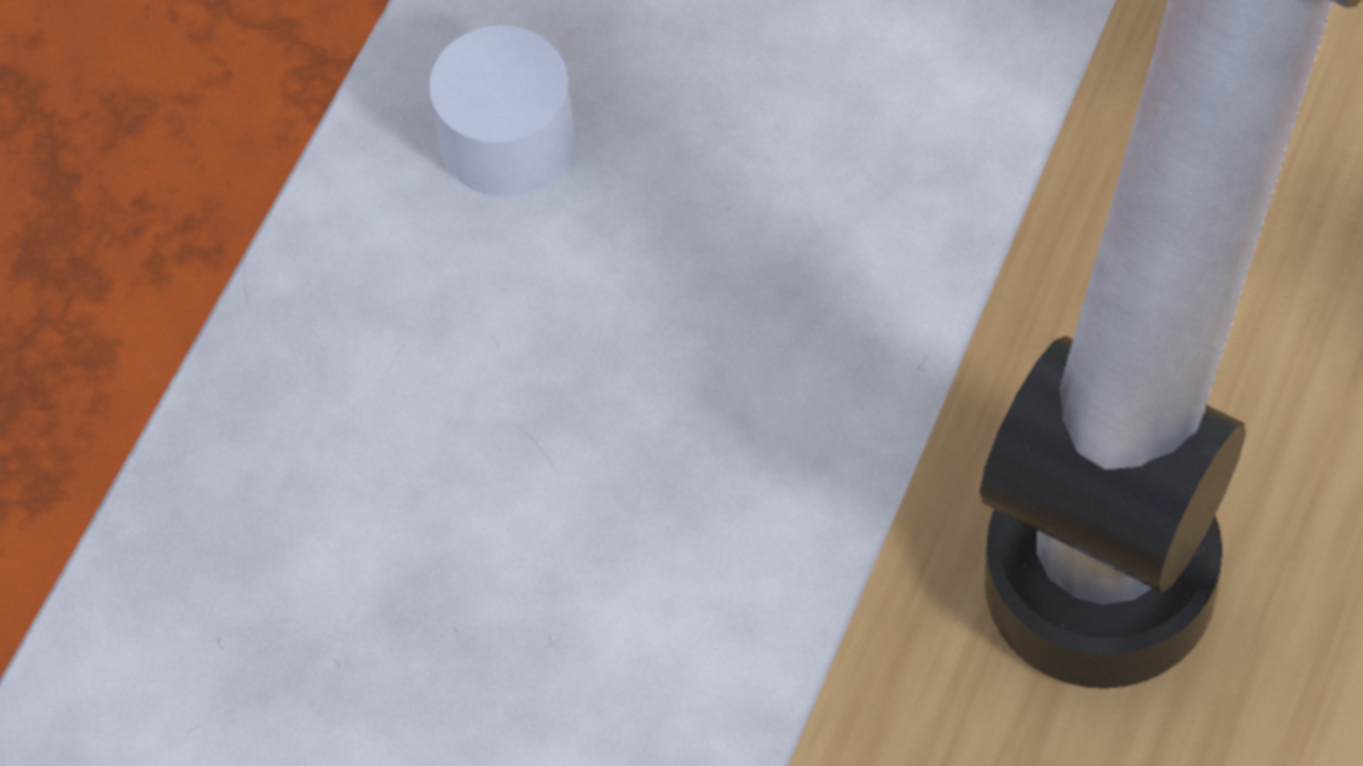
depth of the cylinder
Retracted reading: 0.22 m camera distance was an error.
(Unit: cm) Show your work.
Physical size ≈ 4.6 cm
Edge pixels: (435, 119), (569, 102)
Apparent size = √((569 − 435)² + (119 − 102)²) = 135 px
Focal length ≈ 4260 px
Depth = focal length × physical size ÷ apparent size = 4260 × 4.6 ÷ 135 = 145.2 cm
